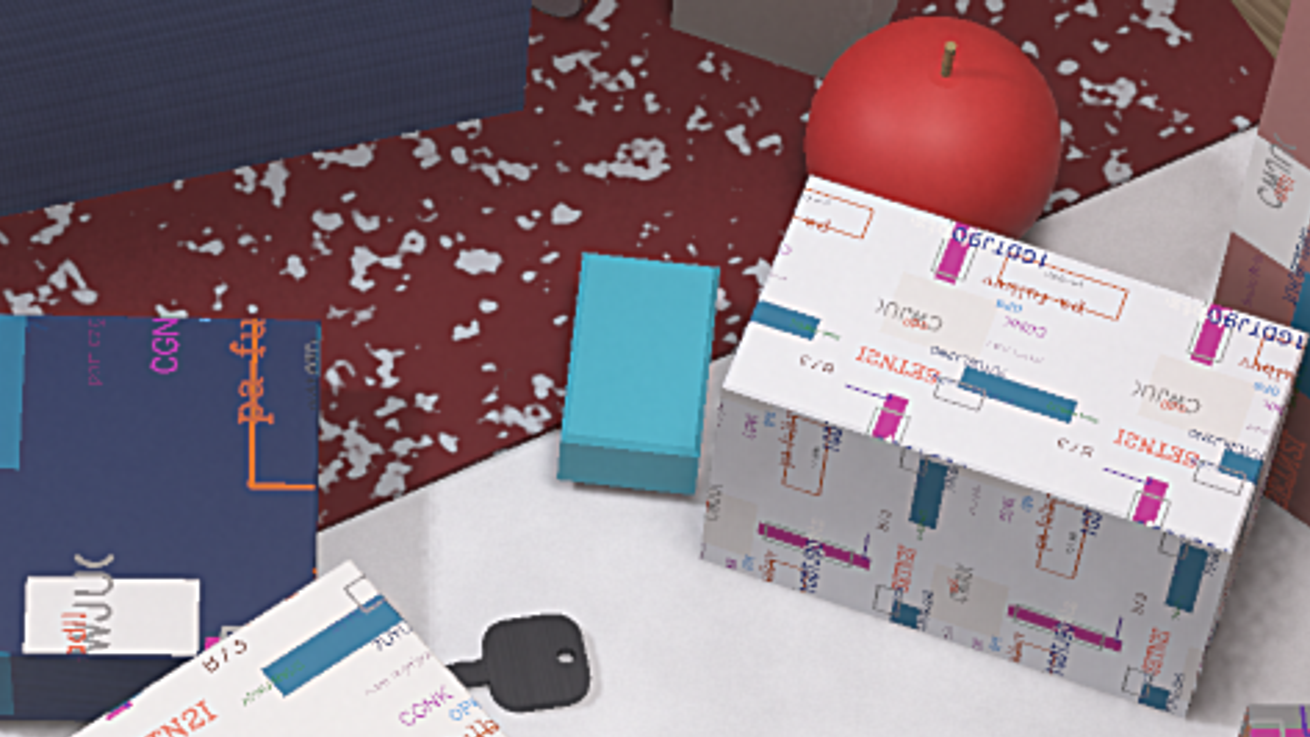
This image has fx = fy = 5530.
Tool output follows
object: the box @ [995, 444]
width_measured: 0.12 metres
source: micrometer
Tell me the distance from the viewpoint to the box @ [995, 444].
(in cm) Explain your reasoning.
True size = 12.0 cm (from the question)
Endpoints: (735, 358), (1251, 527)
Size in pixels = sqrt((1251 - 735)**2 + (527 - 358)**2) = 543 px
Distance = focal length * true size / size in pixels = 5530 * 12.0 / 543 = 122.2 cm
